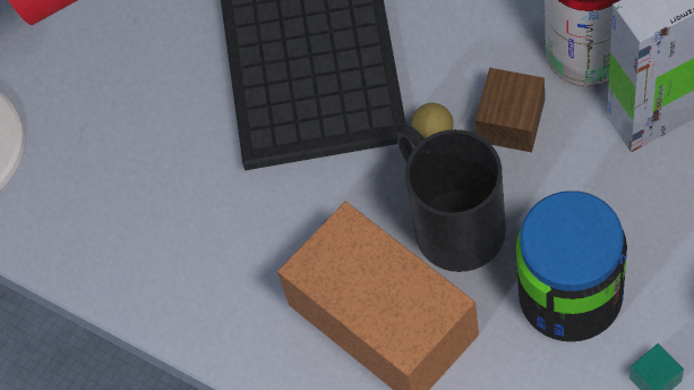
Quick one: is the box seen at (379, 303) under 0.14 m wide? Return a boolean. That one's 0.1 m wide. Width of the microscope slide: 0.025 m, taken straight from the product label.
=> True.
